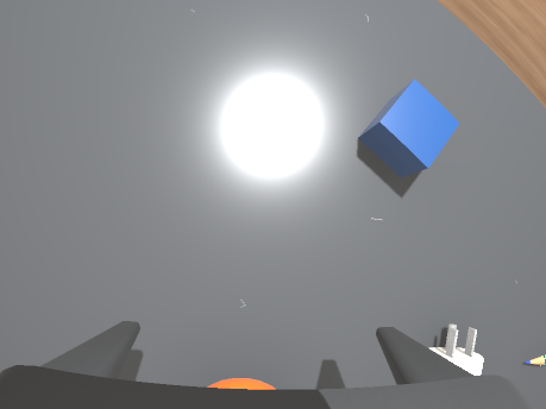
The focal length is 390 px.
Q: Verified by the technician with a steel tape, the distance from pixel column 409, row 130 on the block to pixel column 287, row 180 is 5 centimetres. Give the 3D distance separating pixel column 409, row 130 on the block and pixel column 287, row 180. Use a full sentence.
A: In the real scene, pixel column 409, row 130 on the block and pixel column 287, row 180 are separated by 5 centimetres, point to point.
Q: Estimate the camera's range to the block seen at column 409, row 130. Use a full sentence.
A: The z-distance from the camera to the block seen at column 409, row 130 is 13 centimetres.
